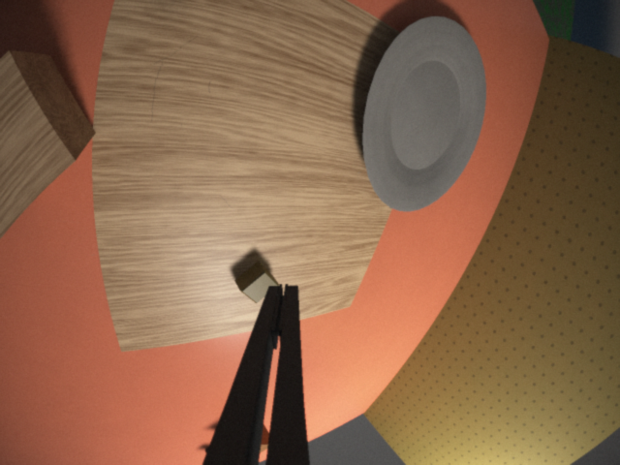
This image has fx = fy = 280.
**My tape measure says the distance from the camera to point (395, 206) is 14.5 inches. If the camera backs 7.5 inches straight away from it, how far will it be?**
22 inches

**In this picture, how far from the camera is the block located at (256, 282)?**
12 inches

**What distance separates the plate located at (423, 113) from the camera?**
13 inches

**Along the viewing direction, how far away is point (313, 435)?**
37.1 inches

